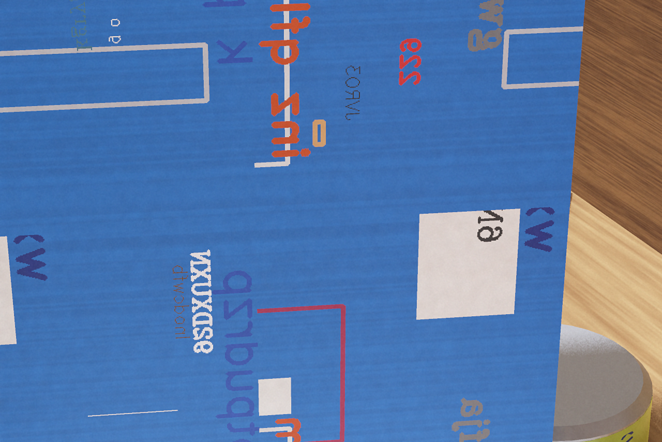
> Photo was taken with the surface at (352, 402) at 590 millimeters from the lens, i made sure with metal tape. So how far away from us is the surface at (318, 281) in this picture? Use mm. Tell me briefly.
567 millimeters from the camera.
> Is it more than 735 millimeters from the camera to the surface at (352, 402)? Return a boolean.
false
